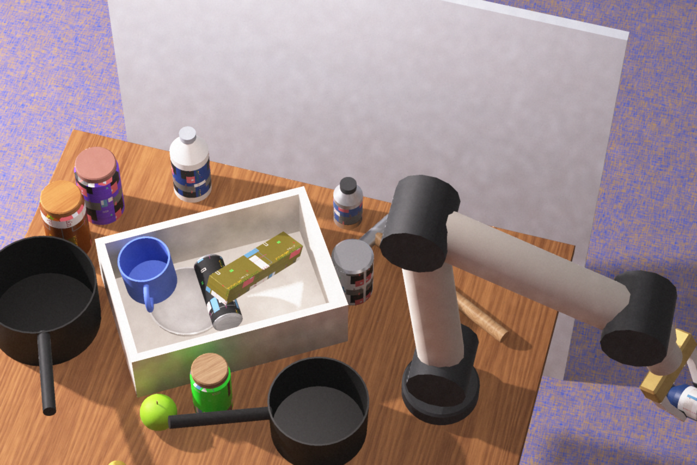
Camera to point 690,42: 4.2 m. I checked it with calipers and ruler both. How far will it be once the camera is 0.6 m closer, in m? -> 3.6 m.
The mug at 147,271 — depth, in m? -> 2.93 m.
